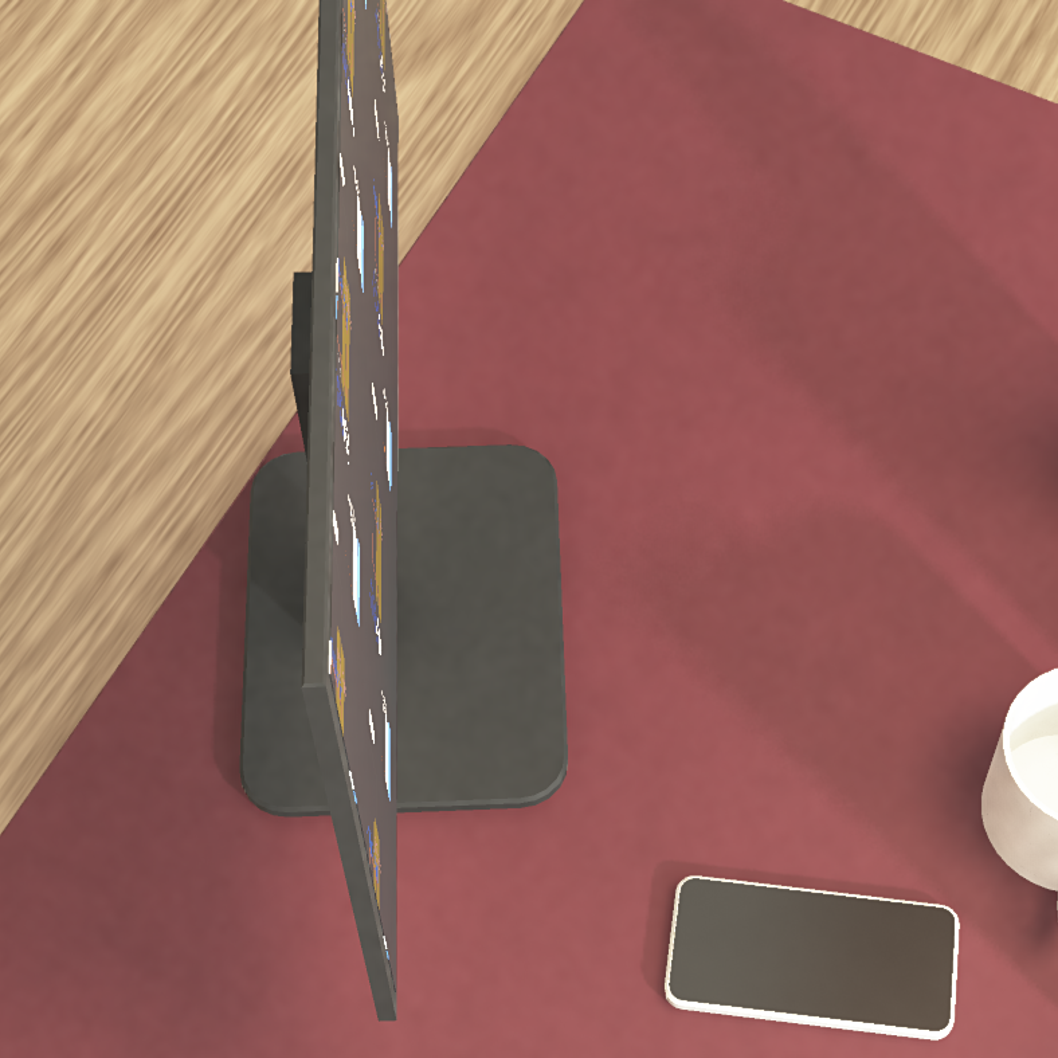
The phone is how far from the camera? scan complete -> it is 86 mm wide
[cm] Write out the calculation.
Physical span = 8.6 cm (your figure)
Endpoints: (806, 1023), (822, 891)
Span in pixels = √((822 - 806)² + (1023 - 891)²) = 133 px
Focal length ≈ 2370 px
Distance from the camera = focal length · physical span / span in pixels = 2370 · 8.6 / 133 = 153.2 cm
